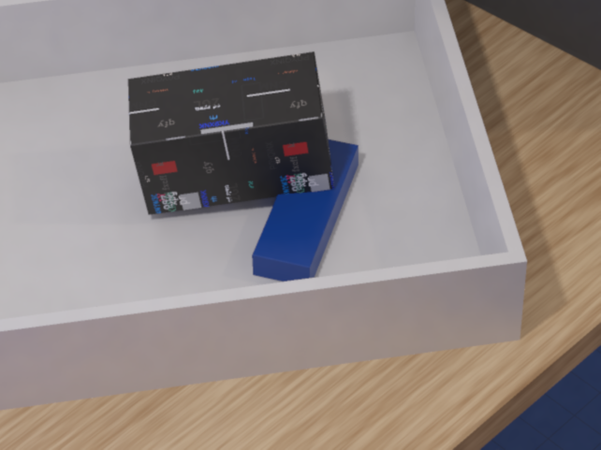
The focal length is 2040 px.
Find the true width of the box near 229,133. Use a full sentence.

The true width of the box near 229,133 is 0.13 m.

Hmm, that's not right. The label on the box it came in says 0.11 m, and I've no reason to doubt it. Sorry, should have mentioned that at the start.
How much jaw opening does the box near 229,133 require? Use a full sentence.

The true width of the box near 229,133 is 0.11 m.

